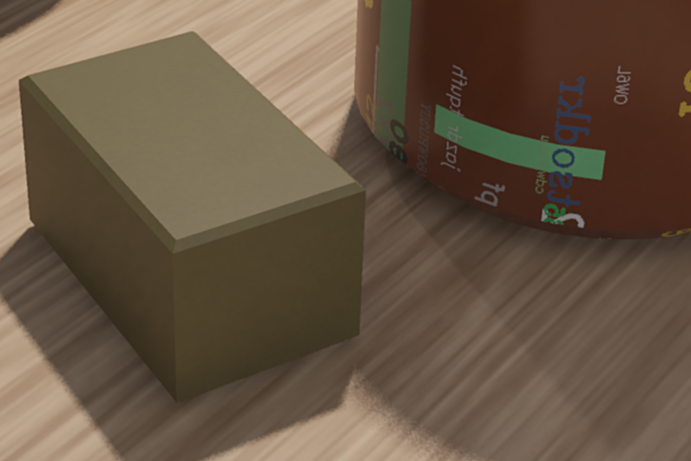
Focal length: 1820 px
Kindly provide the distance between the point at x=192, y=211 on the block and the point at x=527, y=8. Roughly 5.7 centimeters.
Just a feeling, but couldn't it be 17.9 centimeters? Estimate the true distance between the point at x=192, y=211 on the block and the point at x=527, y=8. Roughly 5.7 centimeters.
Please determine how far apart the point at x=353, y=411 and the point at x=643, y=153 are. Roughly 5.8 centimeters.
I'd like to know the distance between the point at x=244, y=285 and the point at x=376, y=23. Roughly 5.9 centimeters.
